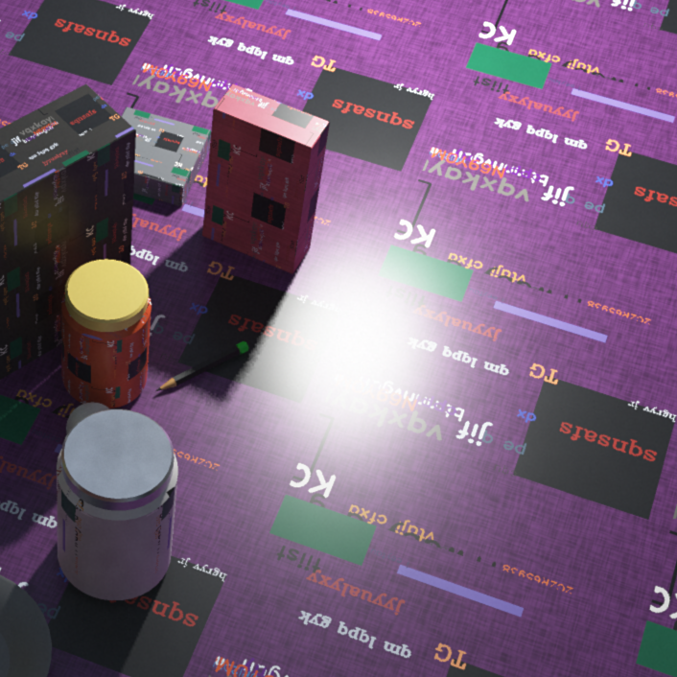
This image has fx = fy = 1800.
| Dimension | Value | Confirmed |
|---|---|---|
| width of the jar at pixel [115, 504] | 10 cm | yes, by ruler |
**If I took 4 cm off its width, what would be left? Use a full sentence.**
That comes to 6 cm.

